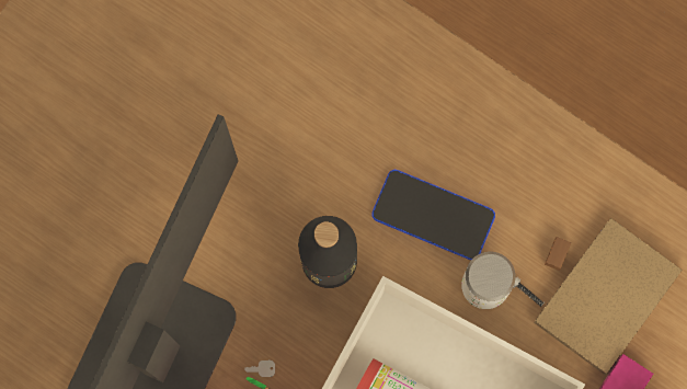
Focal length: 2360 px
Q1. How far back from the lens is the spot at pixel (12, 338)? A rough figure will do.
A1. 3.2 metres.

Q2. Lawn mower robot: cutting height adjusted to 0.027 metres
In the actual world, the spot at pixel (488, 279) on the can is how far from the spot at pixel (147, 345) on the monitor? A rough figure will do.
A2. 0.5 metres.

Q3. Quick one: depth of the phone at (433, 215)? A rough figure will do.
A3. 3.2 metres.

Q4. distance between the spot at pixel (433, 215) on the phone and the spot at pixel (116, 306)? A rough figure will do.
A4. 0.4 metres.

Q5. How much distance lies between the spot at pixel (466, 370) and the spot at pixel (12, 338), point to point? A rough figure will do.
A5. 0.6 metres.

